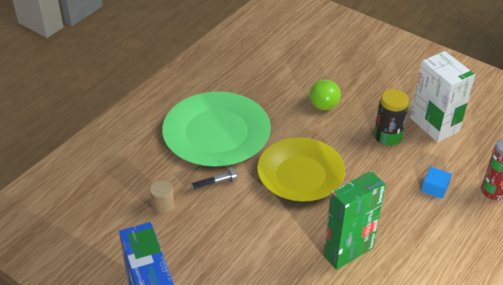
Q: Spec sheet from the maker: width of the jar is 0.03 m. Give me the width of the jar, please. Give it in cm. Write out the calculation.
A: True size ~ 3.0 cm (as stated)
No estimate is needed, so the answer is 3.0 cm.
